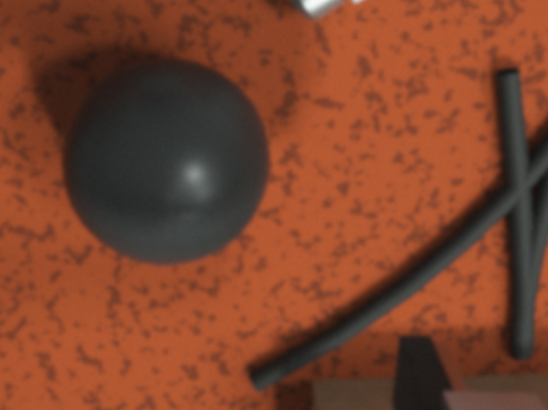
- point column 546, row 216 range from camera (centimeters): 26.8
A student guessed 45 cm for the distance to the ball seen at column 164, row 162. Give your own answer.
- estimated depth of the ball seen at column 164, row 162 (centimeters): 20.1
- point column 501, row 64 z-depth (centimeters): 25.4
